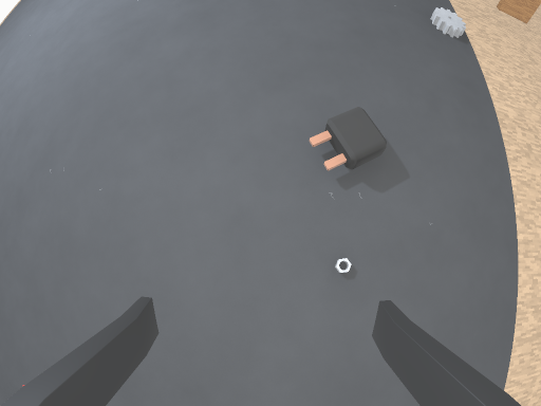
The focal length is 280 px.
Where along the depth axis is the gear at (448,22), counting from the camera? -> 24 centimetres
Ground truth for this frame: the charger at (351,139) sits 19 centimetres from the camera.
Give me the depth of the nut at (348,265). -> 18 centimetres
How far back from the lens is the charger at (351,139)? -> 19 centimetres
